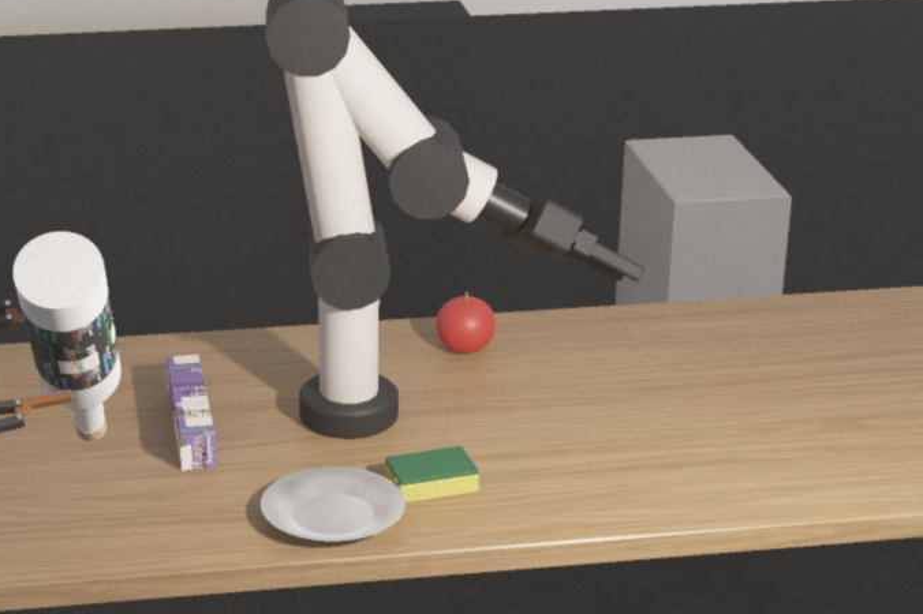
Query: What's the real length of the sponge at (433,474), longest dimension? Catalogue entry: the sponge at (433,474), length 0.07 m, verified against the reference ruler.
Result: 0.07 m.
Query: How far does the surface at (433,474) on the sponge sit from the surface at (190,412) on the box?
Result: 0.22 m.
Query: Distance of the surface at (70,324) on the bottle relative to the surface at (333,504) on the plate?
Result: 0.37 m.
